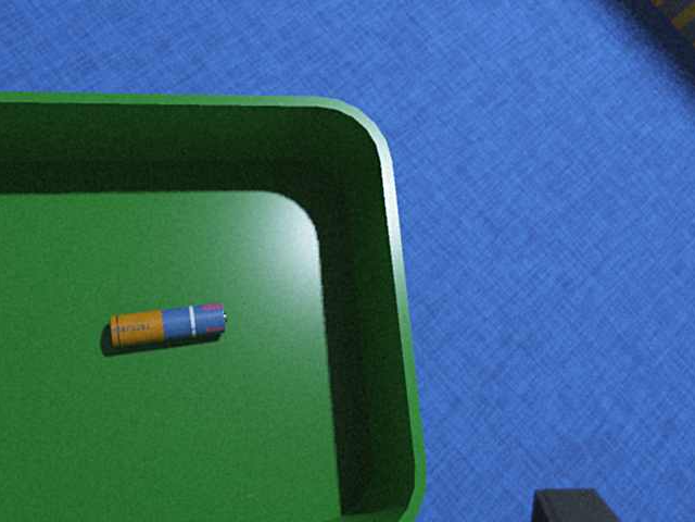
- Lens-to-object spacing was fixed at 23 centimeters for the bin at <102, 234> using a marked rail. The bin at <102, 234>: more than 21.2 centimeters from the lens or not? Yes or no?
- yes
